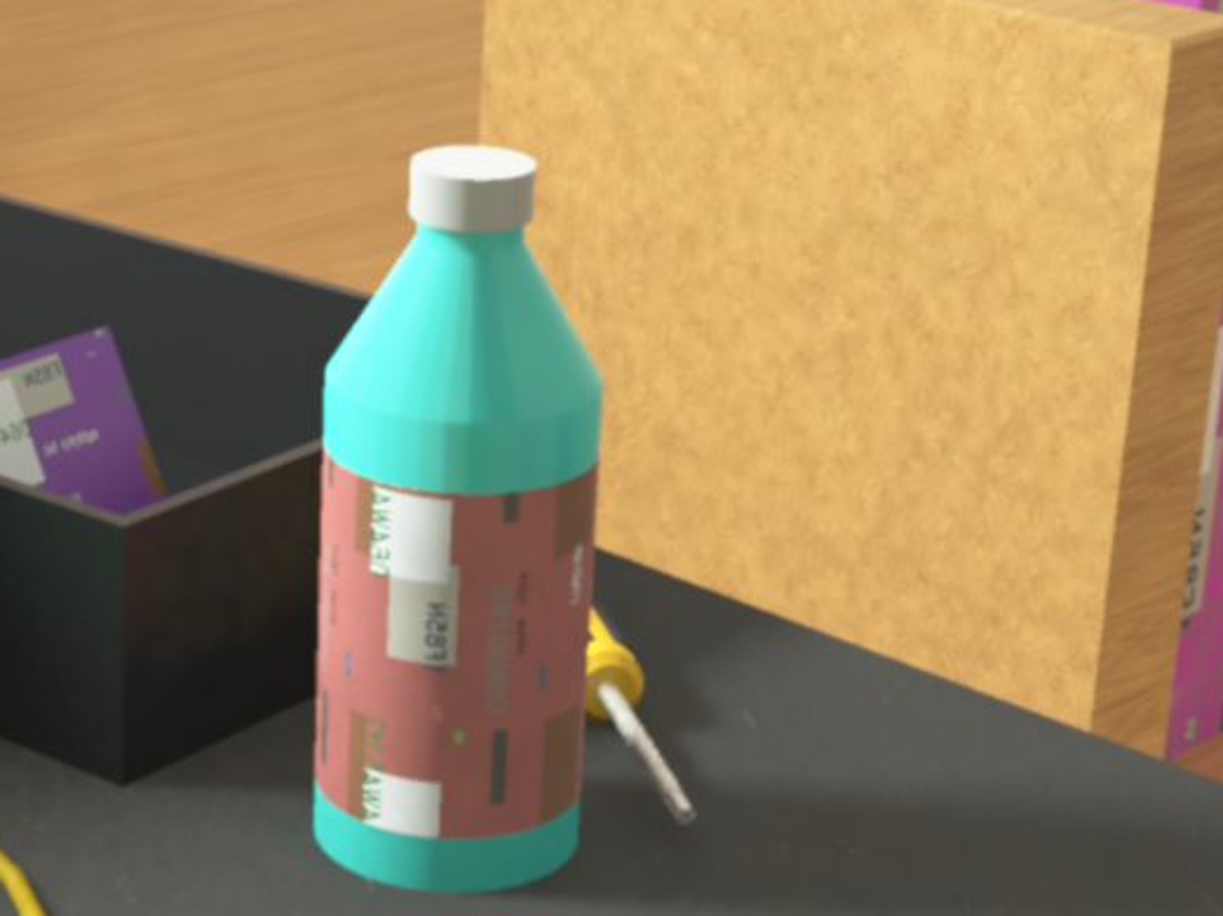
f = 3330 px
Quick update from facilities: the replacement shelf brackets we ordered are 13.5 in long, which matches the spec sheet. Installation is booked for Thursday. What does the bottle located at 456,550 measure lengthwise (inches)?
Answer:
7.3
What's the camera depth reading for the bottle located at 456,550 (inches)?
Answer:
31.6
